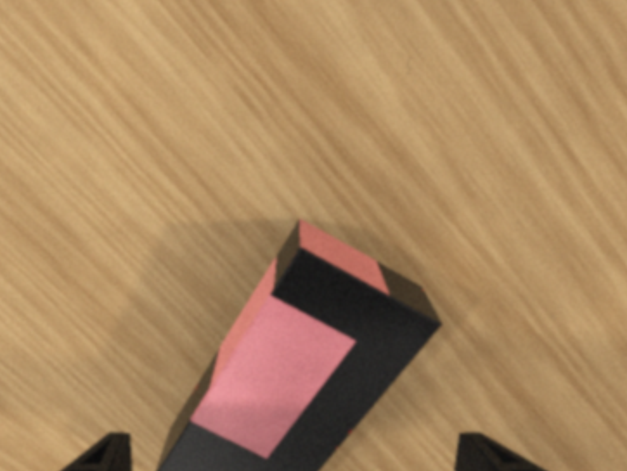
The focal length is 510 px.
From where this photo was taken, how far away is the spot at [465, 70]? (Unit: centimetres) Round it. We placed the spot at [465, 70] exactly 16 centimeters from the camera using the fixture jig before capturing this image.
16
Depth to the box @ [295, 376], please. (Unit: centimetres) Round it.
16
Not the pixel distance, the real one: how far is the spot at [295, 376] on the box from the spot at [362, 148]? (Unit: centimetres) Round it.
7
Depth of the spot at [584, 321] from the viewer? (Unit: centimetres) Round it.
19
